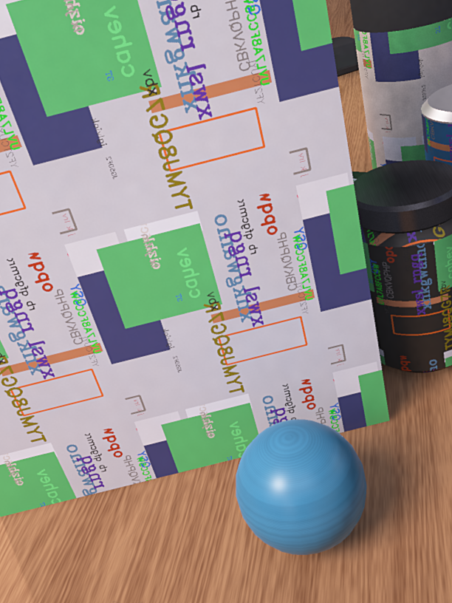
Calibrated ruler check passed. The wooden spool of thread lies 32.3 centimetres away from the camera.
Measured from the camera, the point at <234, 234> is 30.4 centimetres away.
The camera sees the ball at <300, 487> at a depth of 28 centimetres.
